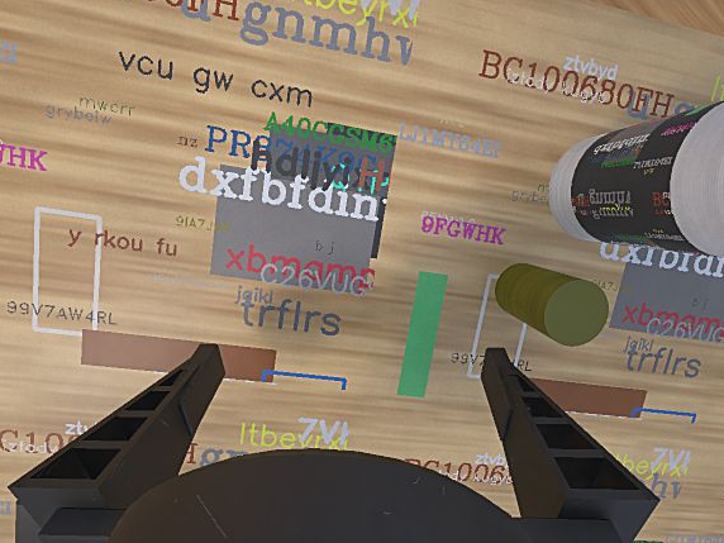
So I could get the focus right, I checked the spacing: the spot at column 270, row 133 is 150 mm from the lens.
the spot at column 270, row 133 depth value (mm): 150
